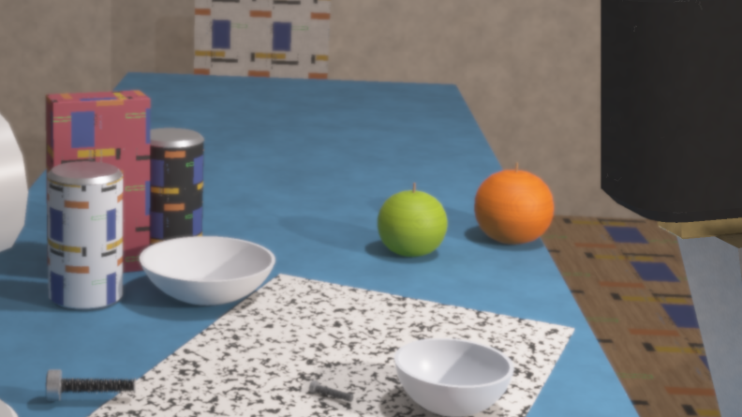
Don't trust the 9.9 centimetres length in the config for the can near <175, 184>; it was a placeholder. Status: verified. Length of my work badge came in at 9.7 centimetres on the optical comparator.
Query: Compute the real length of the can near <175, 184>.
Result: 10.9 centimetres
